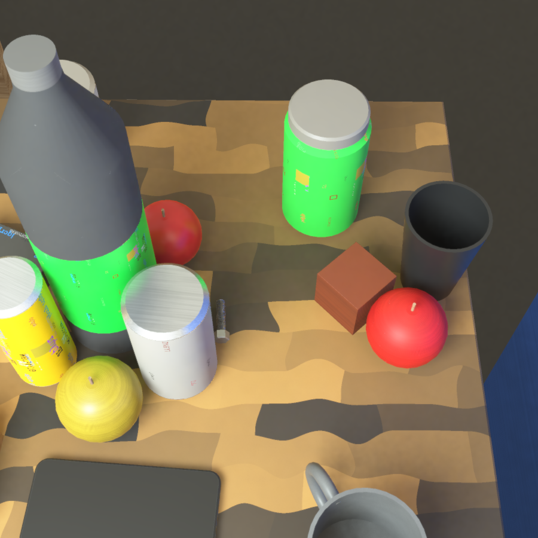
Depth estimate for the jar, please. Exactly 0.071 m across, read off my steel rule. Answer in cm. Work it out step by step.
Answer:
Physical size = 7.1 cm (as stated)
Edges: (283, 151), (365, 164)
Size in the image = √((365 − 283)² + (164 − 151)²) = 83 px
Focal length ≈ 800 px
Distance from the camera = focal length × physical size / size in the image = 800 × 7.1 / 83 = 68.4 cm
